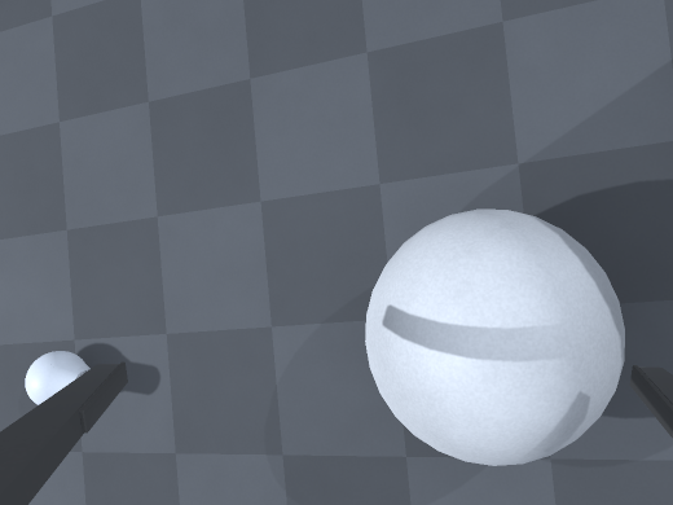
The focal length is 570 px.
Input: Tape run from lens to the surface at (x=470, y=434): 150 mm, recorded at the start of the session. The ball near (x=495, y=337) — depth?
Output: The distance between the lens and the ball near (x=495, y=337) is 141 mm.
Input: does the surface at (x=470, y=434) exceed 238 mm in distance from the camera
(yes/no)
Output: No.
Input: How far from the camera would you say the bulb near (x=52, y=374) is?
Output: The distance between the lens and the bulb near (x=52, y=374) is 266 mm.
